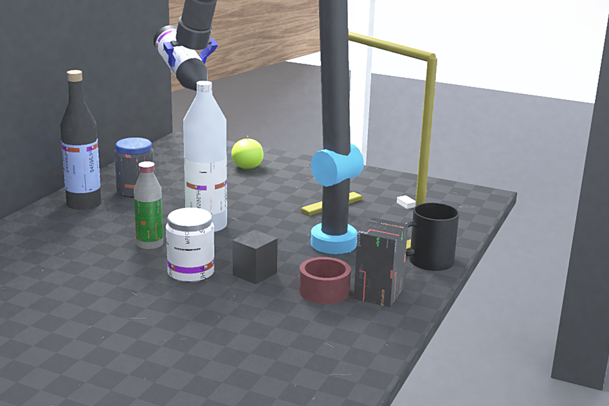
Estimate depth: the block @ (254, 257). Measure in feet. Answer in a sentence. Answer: It's roughly 5.4 feet from the lens.
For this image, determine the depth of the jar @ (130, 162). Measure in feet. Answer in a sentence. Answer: The camera is 6.5 feet from the jar @ (130, 162).
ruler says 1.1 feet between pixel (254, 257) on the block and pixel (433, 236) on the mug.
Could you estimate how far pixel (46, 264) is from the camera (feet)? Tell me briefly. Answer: 5.4 feet from the camera.
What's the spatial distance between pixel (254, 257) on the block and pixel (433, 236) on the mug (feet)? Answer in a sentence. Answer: I'll go with the given 1.1 feet.
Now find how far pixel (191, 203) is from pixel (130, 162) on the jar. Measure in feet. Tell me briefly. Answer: Straight line: 0.7 feet.
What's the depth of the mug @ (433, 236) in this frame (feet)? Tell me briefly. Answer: 5.4 feet from the camera.
